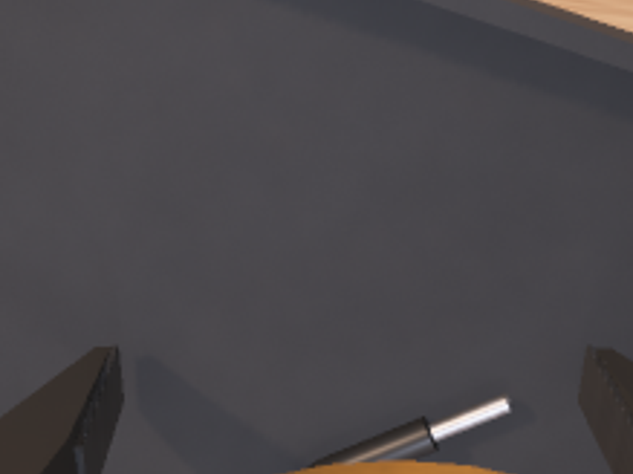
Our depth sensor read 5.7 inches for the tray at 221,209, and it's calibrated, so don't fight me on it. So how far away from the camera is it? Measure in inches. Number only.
5.7
